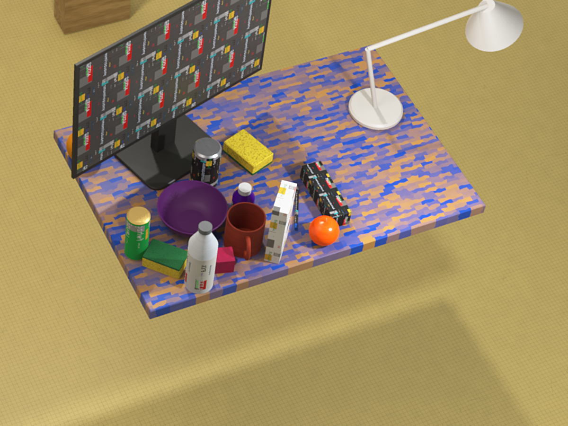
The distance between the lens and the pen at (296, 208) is 399 centimeters.
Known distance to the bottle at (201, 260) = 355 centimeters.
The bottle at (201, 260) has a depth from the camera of 355 centimeters.
